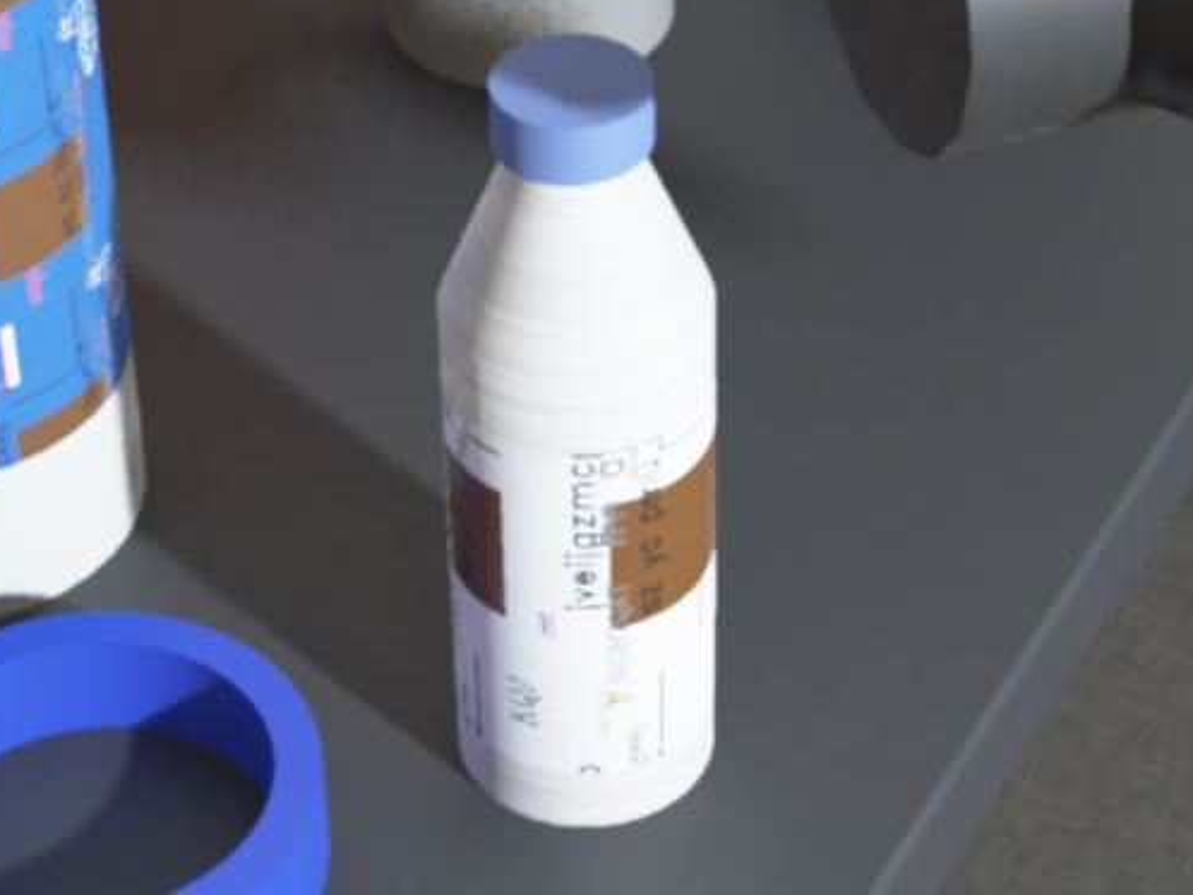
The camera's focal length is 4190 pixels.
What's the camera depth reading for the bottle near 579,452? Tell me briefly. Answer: I'd say 78.6 centimetres.
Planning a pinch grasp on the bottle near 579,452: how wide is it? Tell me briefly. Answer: That'd be about 5.1 centimetres.
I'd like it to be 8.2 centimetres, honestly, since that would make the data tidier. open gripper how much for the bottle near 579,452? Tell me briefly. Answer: Around 5.1 centimetres across.
